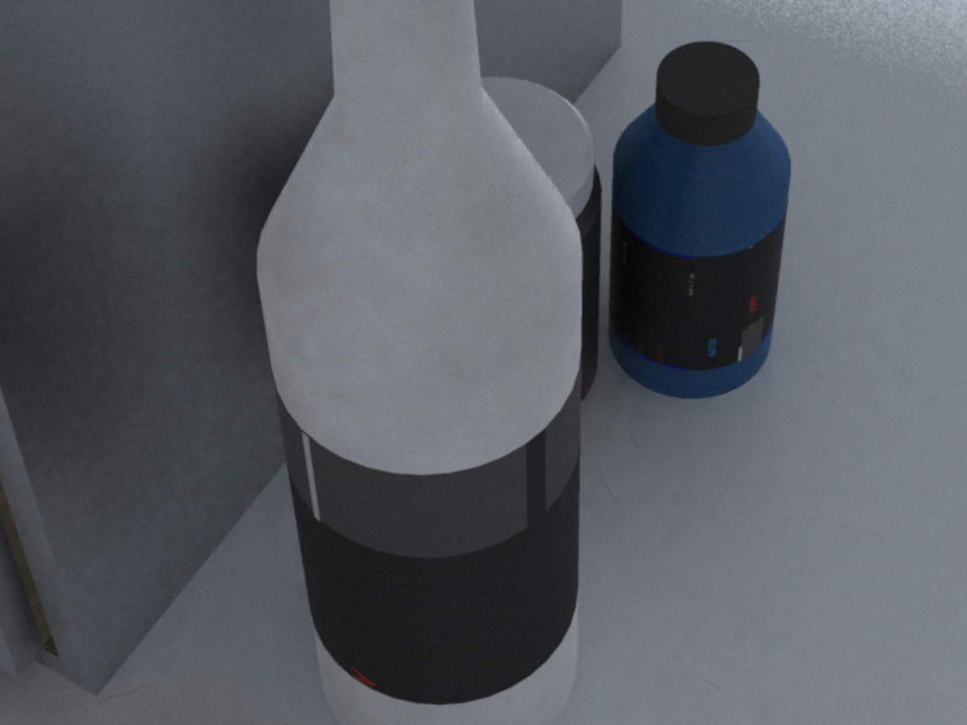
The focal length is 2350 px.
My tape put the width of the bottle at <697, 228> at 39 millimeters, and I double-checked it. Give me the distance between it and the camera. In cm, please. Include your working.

Actual span ≈ 3.9 cm (your figure)
Opposite edges: (611, 216), (784, 223)
Span in the image = √((784 − 611)² + (223 − 216)²) = 173 px
Depth = focal length × actual span ÷ span in the image = 2350 × 3.9 ÷ 173 = 53.0 cm
